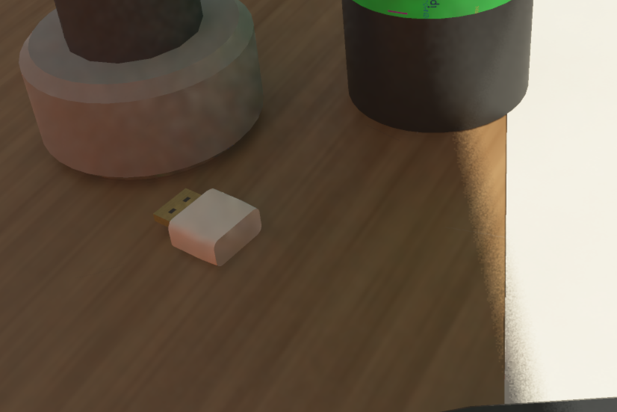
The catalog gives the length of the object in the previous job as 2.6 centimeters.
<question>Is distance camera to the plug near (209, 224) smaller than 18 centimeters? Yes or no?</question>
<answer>no</answer>
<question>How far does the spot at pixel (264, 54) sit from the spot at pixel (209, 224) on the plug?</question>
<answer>I get 10.8 centimeters.</answer>
